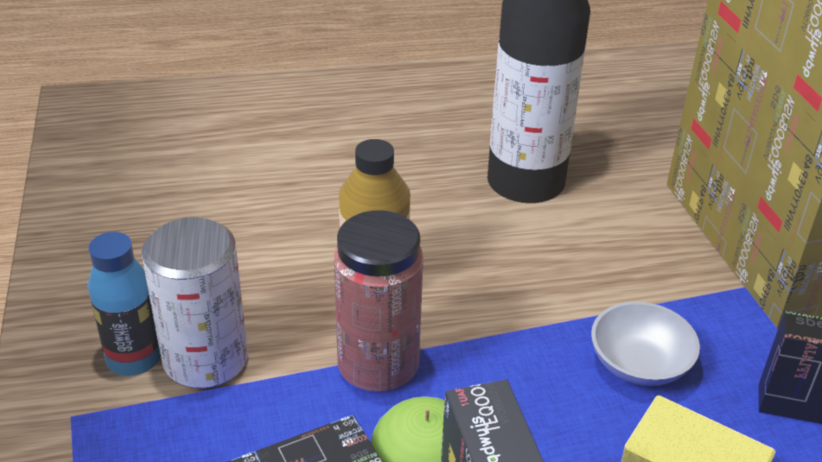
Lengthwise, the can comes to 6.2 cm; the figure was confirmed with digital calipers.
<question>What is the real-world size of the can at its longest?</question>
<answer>6.2 cm</answer>
